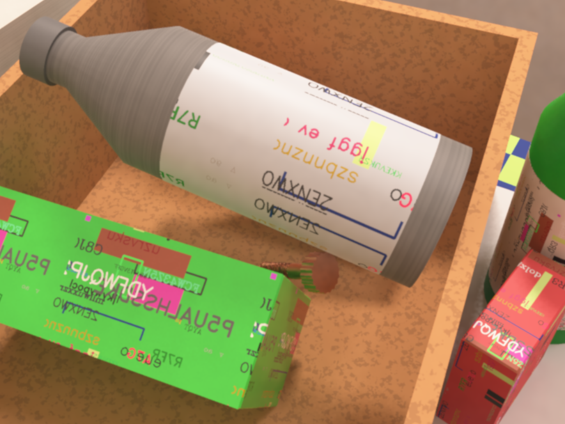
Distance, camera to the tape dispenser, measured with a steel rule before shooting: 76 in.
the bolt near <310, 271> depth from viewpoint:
13.3 in
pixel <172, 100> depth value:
12.4 in
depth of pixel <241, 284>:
12.8 in
